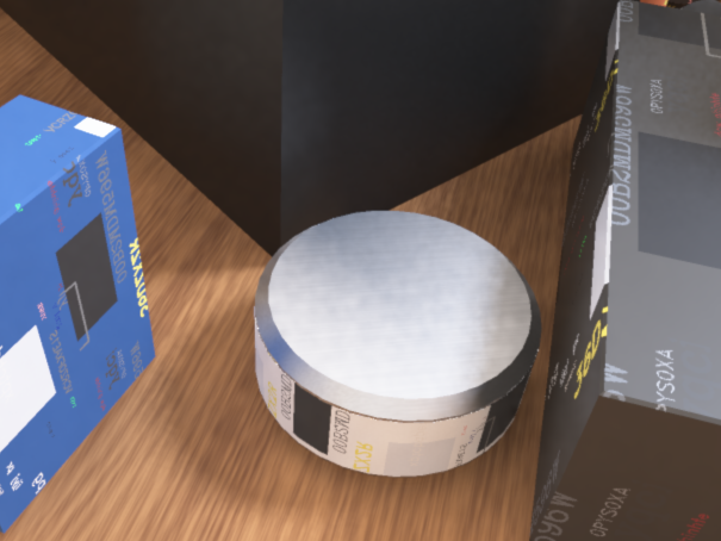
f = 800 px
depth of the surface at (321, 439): 22 cm.
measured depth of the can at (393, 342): 21.9 cm.
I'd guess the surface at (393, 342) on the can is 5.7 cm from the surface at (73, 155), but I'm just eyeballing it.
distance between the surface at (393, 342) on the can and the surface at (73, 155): 9.6 cm.
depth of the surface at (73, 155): 18.4 cm.
